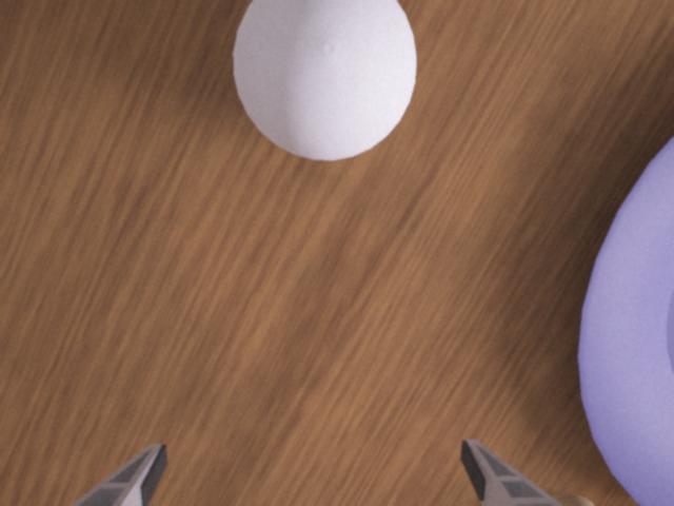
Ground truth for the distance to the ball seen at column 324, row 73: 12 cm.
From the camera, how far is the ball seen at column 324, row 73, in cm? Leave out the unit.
12
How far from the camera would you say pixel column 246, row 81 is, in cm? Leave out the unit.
13
